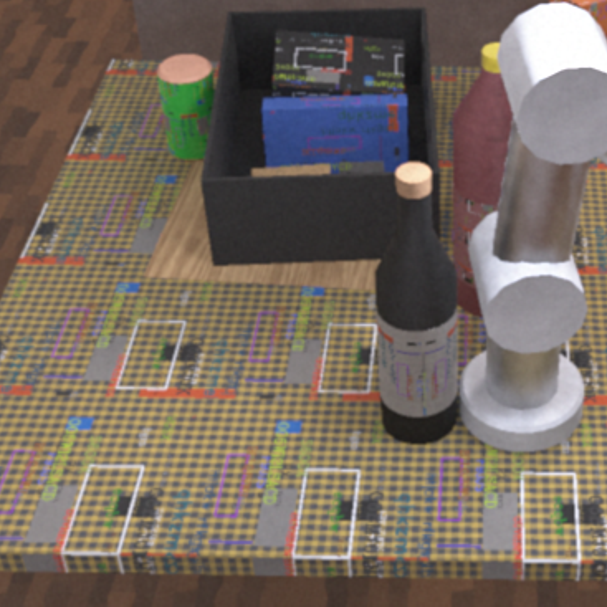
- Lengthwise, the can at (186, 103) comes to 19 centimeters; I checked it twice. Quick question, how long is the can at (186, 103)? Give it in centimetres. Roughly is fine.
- 19 centimeters
